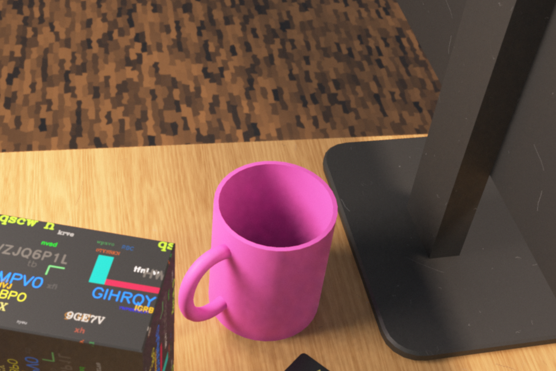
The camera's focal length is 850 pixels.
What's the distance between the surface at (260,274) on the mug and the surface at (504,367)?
19.3 centimeters.
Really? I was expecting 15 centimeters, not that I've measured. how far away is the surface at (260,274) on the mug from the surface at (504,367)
19.3 centimeters.
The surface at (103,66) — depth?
223.6 centimeters.
